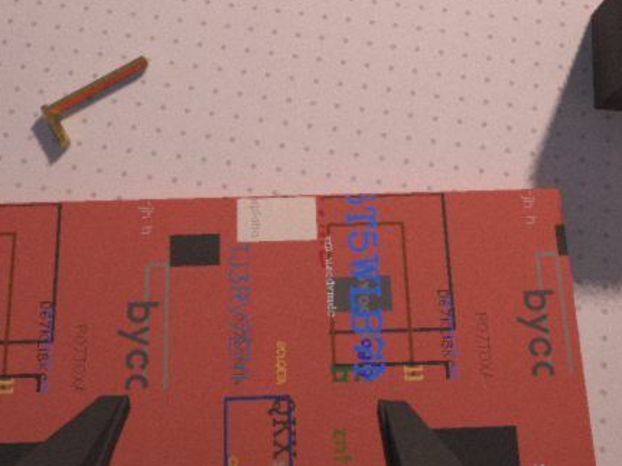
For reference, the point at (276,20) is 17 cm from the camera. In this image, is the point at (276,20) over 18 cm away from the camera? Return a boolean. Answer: false
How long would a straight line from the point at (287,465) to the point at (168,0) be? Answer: 15 cm
